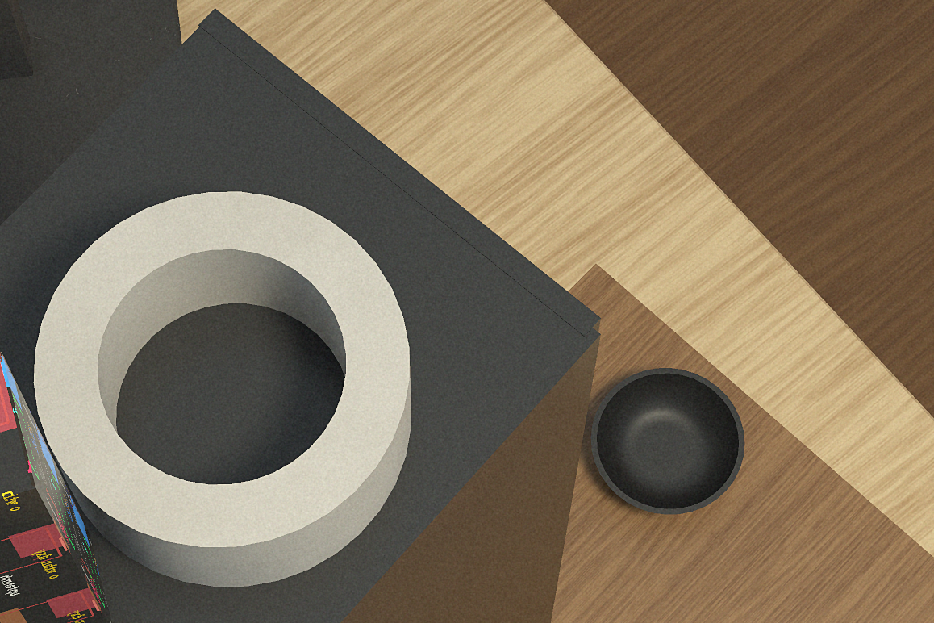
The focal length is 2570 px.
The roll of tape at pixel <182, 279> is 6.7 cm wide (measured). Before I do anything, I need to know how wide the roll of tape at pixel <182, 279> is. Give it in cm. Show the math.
Actual size = 6.7 cm (given)
Answer: 6.7 cm
